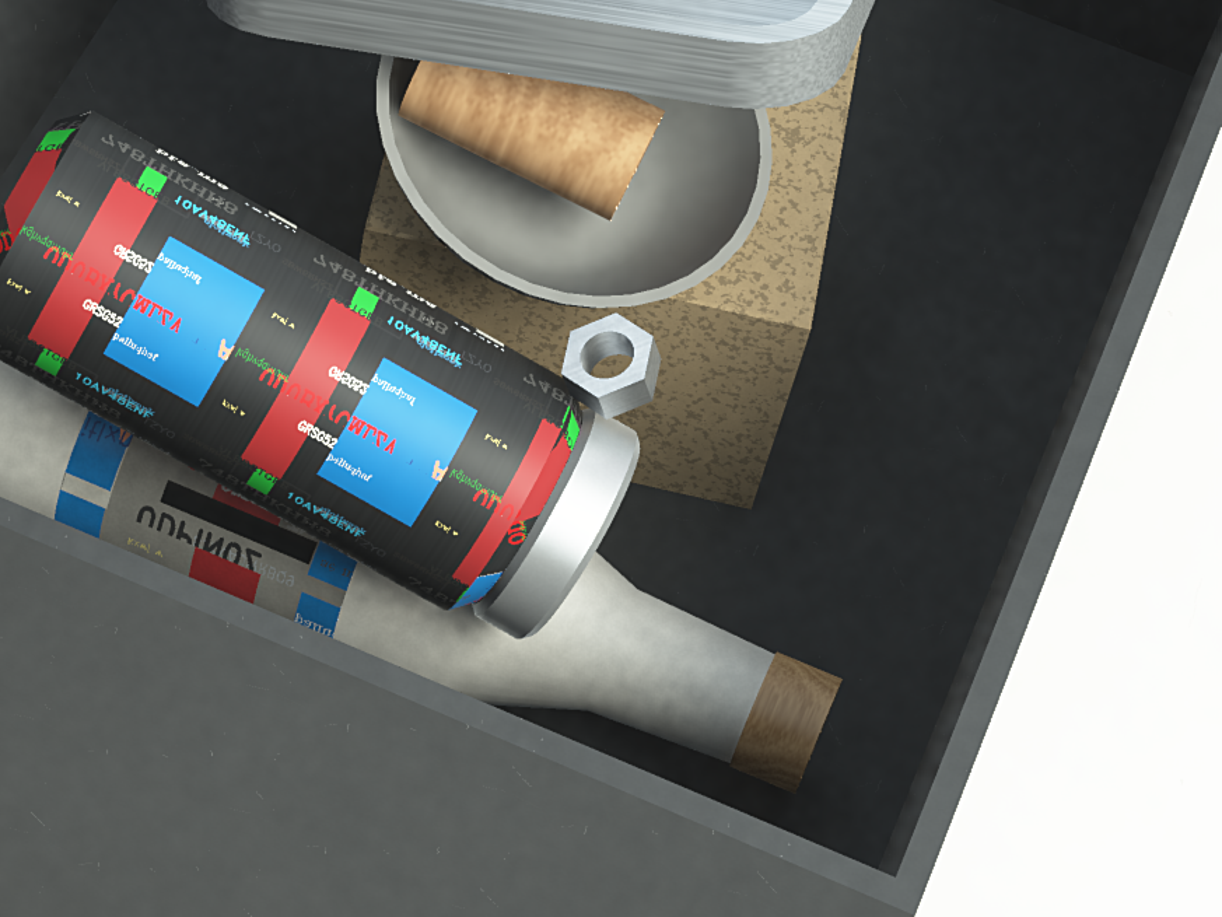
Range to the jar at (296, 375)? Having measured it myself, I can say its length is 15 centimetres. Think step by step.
Physical span = 15.0 cm (your figure)
Opposite edges: (1, 210), (596, 548)
Apparent span = √((596 - 1)² + (548 - 210)²) = 684 px
Focal length ≈ 3600 px
Distance from the camera = focal length · physical span / apparent span = 3600 · 15.0 / 684 = 78.9 cm
